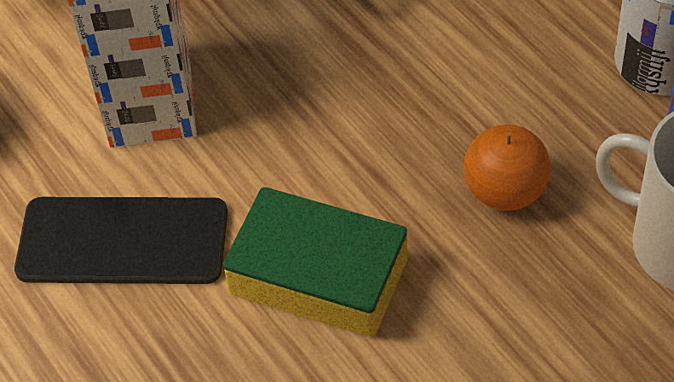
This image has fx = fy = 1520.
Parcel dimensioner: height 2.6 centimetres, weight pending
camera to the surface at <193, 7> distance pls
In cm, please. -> 126
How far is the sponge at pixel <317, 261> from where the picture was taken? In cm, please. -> 106
